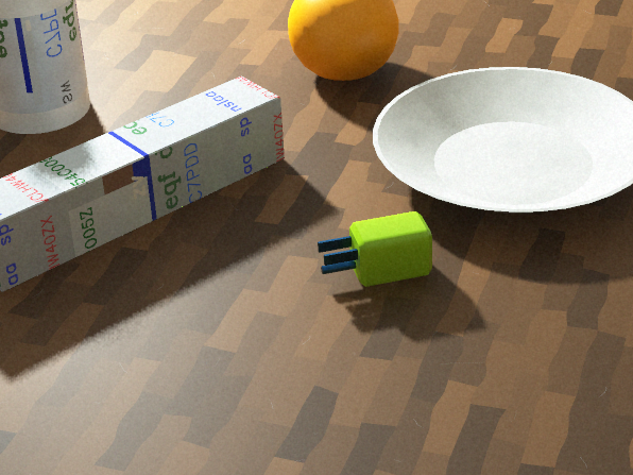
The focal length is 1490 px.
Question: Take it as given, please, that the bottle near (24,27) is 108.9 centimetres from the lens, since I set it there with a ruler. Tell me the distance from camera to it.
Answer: The answer is 108.9 centimetres.

